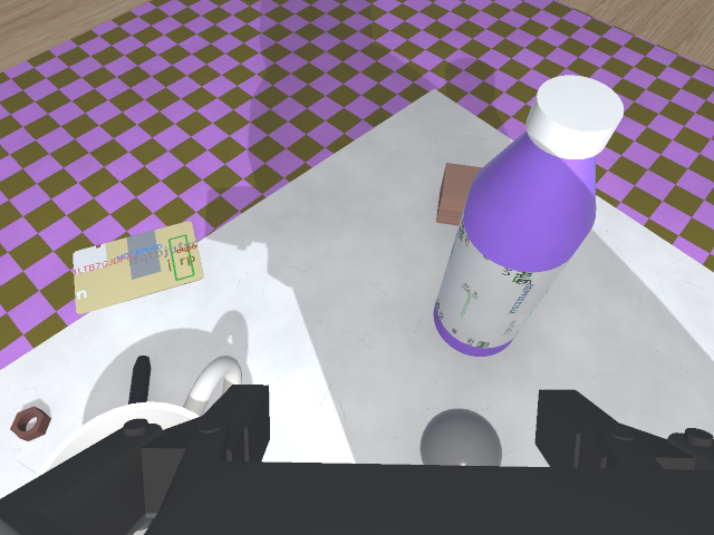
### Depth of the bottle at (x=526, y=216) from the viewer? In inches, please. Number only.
7.6

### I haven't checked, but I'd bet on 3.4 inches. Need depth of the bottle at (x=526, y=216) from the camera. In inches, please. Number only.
7.6

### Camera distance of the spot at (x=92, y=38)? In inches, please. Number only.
19

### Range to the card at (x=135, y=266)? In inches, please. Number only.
13.4

